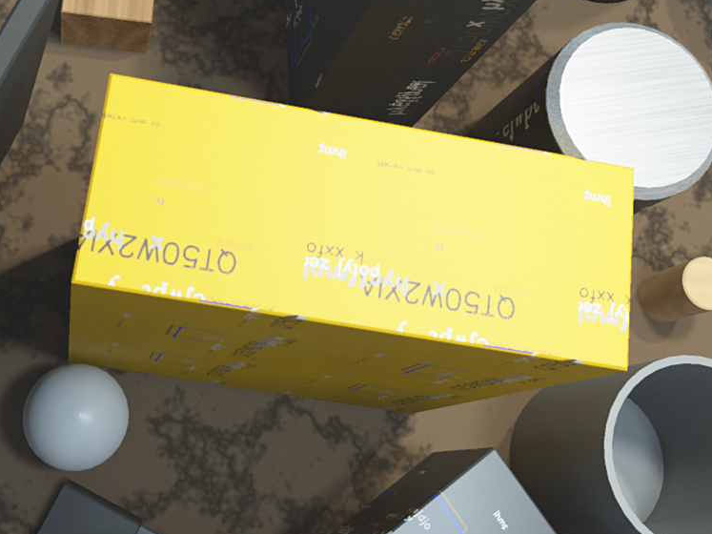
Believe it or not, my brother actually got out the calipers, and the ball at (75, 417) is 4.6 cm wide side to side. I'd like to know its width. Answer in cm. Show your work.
True size ≈ 4.6 cm (as stated)
No estimate is needed, so the answer is 4.6 cm.
